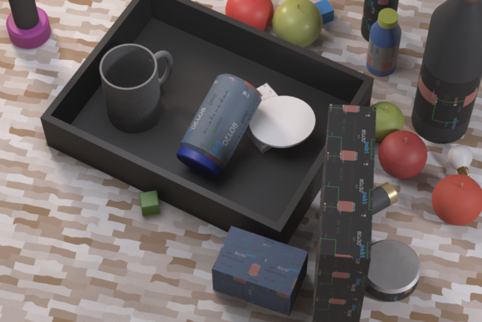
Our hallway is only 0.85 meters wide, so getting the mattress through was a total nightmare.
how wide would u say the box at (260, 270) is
roughly 0.12 meters
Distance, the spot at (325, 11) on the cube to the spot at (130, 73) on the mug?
roughly 0.34 meters
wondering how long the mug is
roughly 0.14 meters
